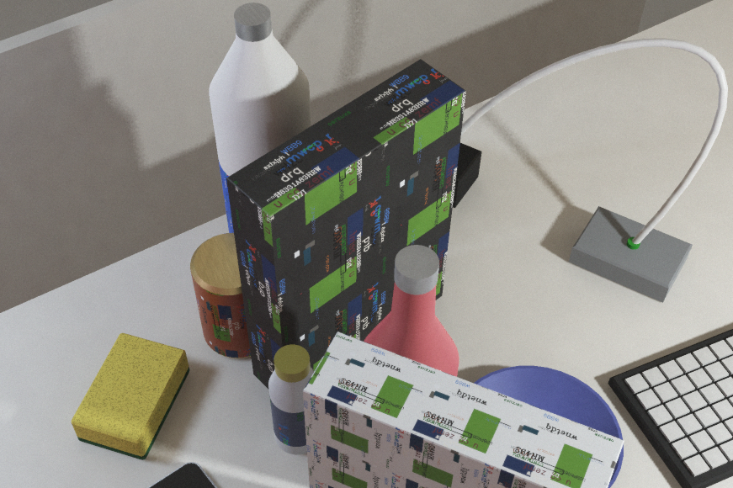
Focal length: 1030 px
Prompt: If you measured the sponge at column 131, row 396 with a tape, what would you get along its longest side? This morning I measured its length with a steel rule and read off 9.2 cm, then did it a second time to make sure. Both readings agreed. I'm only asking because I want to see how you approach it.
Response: 9.2 cm

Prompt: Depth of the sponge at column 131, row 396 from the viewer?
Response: 78.5 cm

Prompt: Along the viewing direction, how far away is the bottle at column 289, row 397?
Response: 72.3 cm

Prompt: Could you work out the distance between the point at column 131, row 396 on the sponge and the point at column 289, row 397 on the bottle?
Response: 13.7 cm

